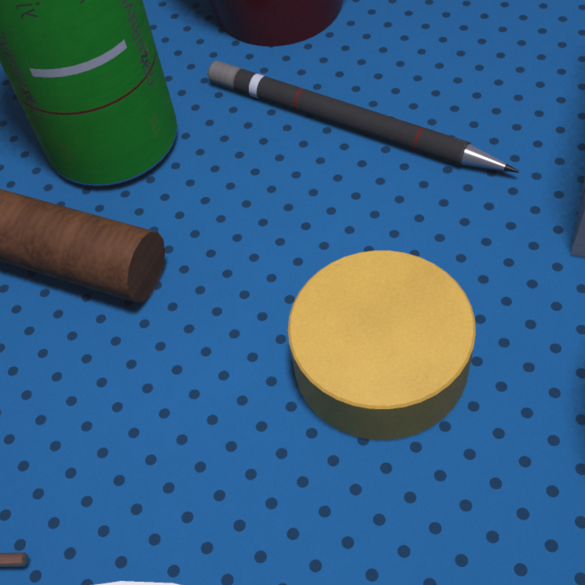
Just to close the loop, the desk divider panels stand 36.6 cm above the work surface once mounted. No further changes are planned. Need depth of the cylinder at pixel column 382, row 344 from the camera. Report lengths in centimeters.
24.1 cm

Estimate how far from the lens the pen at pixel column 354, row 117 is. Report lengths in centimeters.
31.4 cm

